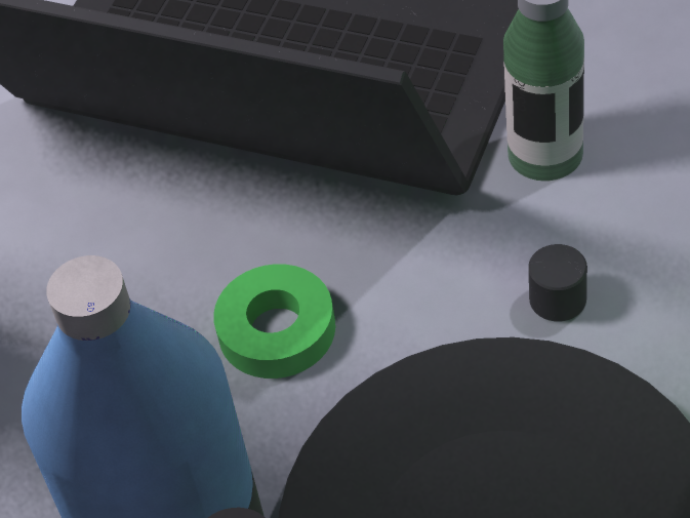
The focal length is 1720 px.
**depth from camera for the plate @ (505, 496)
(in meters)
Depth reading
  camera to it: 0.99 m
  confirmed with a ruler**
0.99 m.

